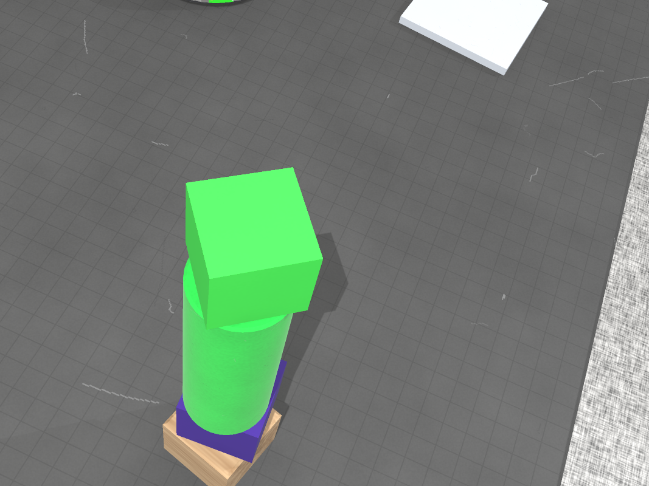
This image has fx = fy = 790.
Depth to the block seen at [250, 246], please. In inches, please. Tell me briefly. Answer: The depth of the block seen at [250, 246] is 6.7 inches.
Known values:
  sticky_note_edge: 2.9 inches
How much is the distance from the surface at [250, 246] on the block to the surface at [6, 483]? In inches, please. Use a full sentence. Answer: Between the surface at [250, 246] on the block and the surface at [6, 483], the distance is 7.2 inches.
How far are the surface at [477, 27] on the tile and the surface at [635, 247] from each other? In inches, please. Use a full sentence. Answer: The surface at [477, 27] on the tile and the surface at [635, 247] are 47.9 inches apart.
